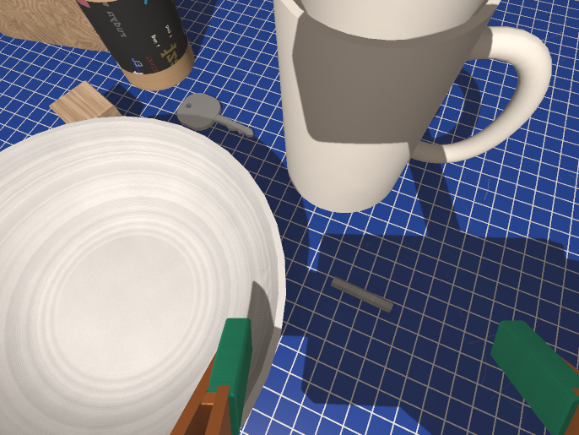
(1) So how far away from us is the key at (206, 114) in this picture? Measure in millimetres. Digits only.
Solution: 215
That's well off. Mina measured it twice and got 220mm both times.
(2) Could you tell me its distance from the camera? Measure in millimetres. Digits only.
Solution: 220
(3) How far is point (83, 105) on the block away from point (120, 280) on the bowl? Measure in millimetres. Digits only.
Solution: 111
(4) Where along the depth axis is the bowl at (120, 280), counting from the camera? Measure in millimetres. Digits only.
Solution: 178
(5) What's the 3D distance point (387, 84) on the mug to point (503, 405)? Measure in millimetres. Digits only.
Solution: 160
